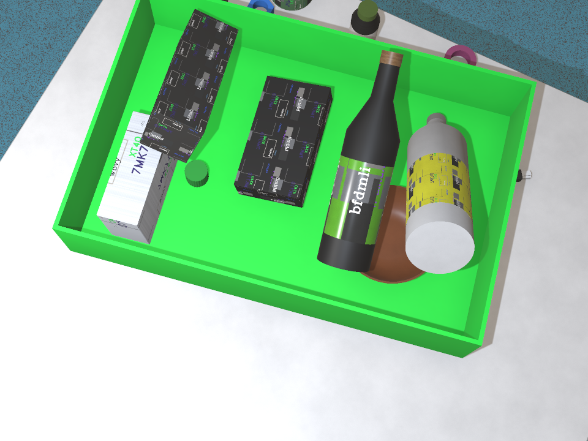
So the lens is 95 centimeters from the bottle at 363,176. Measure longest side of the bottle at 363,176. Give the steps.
Depth: about 95.0 cm, as given
Edges: (342, 269), (392, 52)
Size in the image = sqrt((392 - 342)^2 + (269 - 52)^2) = 223 px
Focal length: about 880 px
True size = depth * size in the image / focal length = 95.0 * 223 / 880 = 24.1 cm
